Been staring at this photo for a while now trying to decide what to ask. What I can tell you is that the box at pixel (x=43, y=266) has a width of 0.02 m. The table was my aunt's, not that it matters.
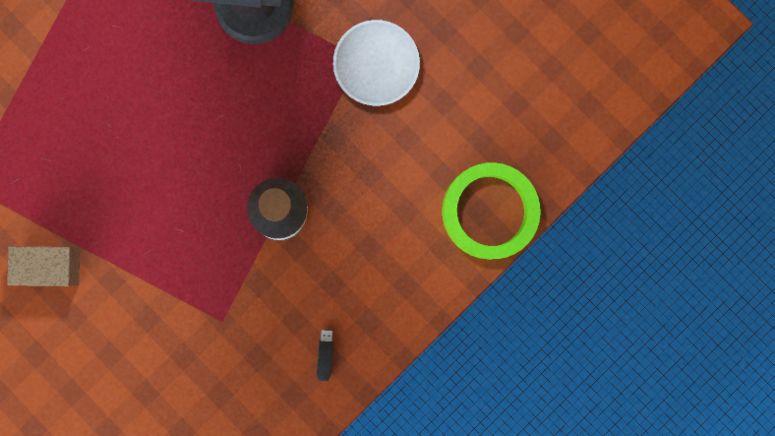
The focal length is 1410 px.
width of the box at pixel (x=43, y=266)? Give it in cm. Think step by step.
Real span ≈ 2.0 cm (from the question)
So the width is 2.0 cm.
